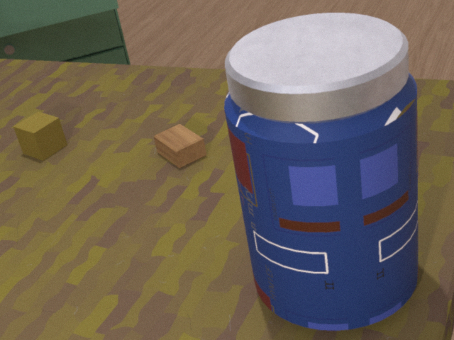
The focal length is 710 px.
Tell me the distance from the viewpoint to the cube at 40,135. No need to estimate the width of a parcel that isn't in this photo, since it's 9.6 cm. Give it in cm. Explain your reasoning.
Real size ~ 3.0 cm
Edges: (20, 143), (62, 128)
Size in pixels = sqrt((62 - 20)**2 + (143 - 128)**2) = 45 px
Depth = focal length * real size / size in pixels = 710 * 3.0 / 45 = 47.3 cm
